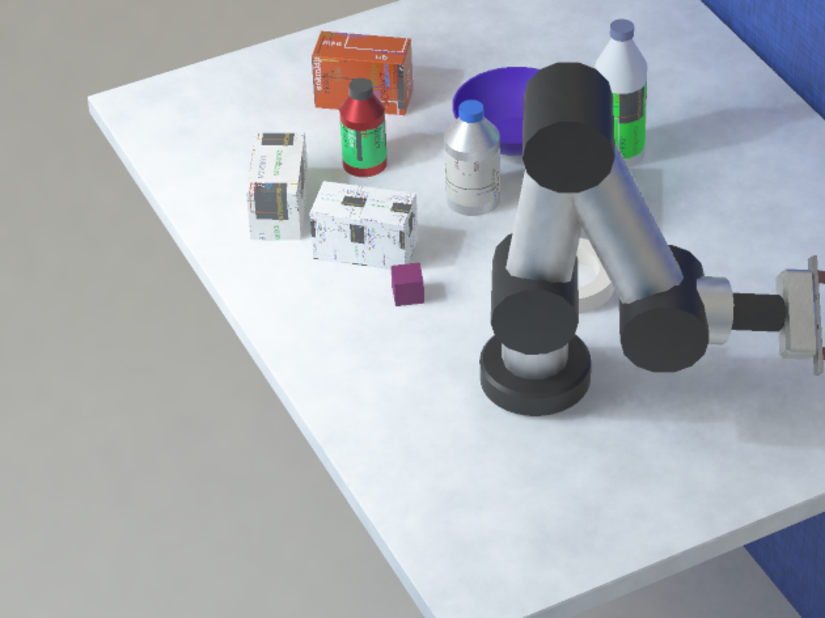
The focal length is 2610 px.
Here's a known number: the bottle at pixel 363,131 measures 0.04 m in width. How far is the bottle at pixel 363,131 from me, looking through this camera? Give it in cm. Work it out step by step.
Real size ≈ 4.0 cm, as given
Edges: (341, 128), (384, 125)
Size in pixels = √((384 − 341)² + (128 − 125)²) = 43 px
Distance = focal length × real size ÷ size in pixels = 2610 × 4.0 ÷ 43 = 242.8 cm
